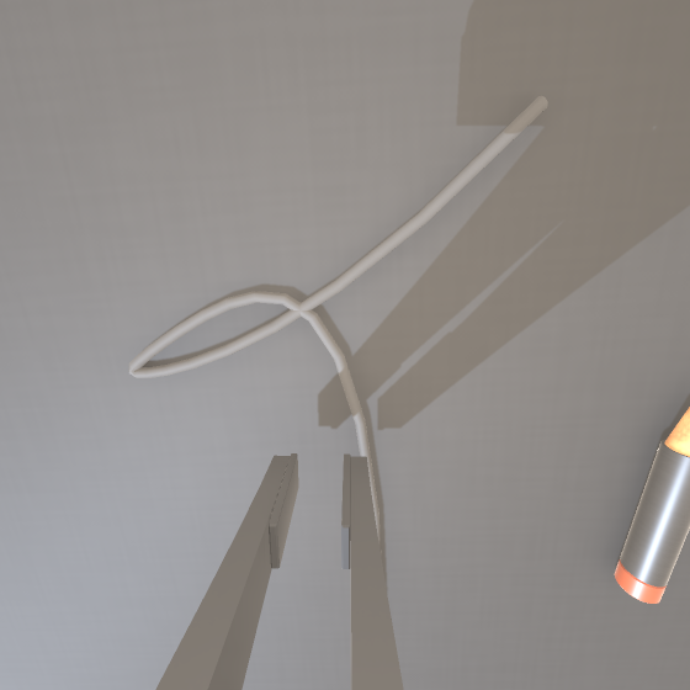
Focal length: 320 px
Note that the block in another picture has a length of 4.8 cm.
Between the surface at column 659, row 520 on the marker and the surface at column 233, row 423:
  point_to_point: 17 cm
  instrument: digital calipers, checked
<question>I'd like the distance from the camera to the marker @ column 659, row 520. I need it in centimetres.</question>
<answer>12.1 cm</answer>
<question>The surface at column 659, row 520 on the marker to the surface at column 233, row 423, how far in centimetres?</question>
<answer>17 cm</answer>
